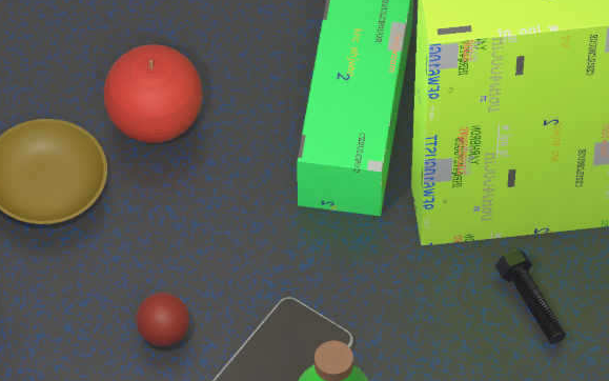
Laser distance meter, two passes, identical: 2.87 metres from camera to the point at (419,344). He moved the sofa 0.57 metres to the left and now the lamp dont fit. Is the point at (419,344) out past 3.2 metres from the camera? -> no
